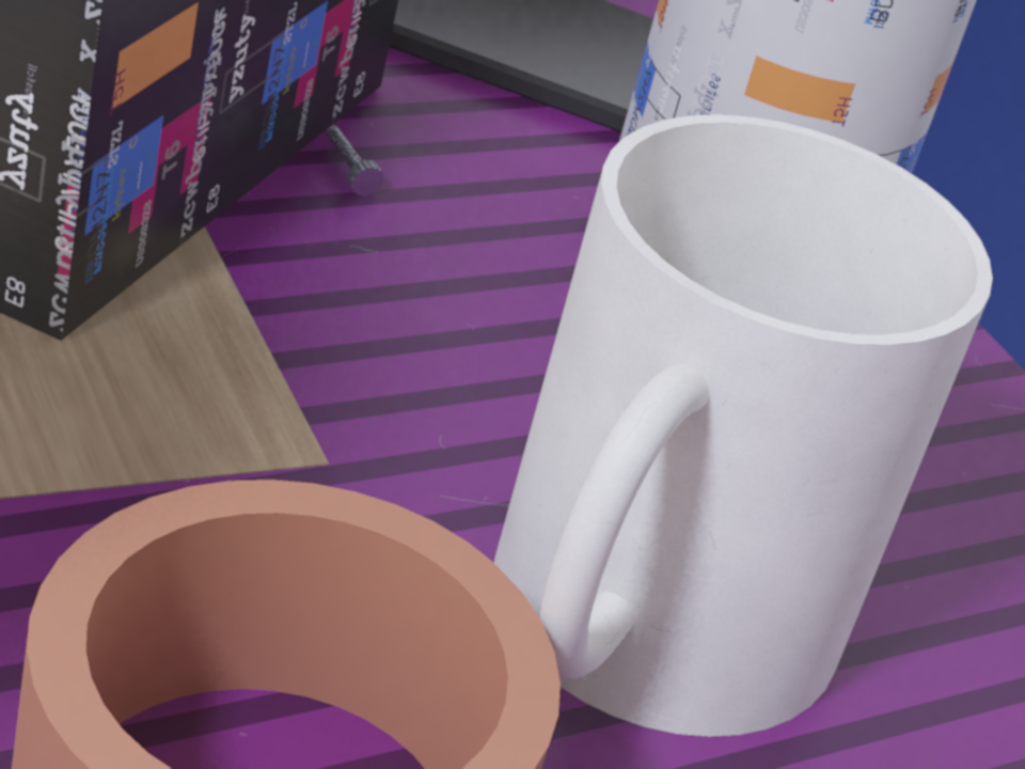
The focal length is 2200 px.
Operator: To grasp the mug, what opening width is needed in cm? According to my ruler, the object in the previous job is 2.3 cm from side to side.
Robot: 8 cm
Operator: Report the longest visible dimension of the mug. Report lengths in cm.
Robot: 13.4 cm
